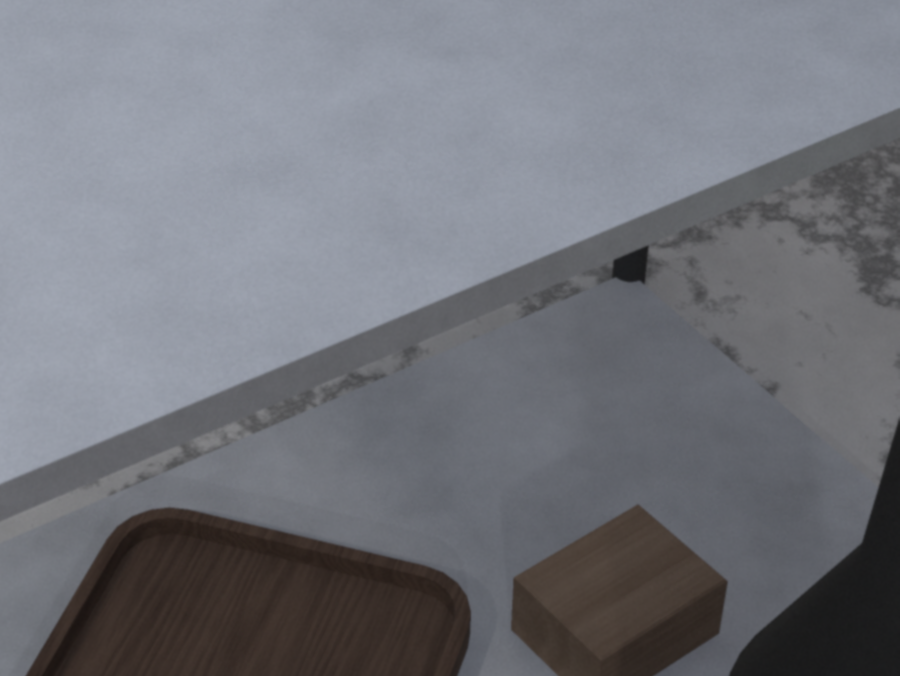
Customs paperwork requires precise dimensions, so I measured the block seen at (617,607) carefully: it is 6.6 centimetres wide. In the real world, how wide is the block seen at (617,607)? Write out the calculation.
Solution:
Actual size: about 6.6 cm, as given
Answer: 6.6 cm
